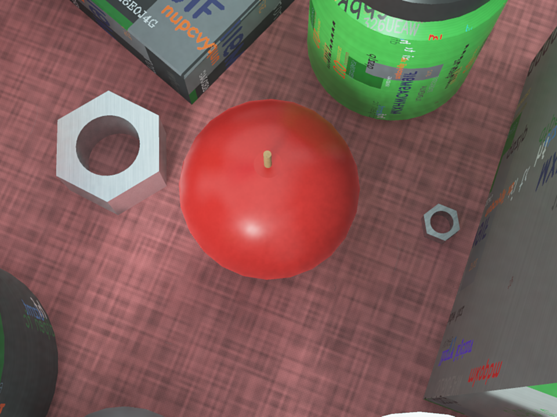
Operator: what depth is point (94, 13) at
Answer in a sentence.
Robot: It's 32.3cm away.
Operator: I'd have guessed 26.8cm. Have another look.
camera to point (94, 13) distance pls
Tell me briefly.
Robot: Looks like 32.3cm.
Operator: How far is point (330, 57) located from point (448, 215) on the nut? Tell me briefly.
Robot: ~7.7cm
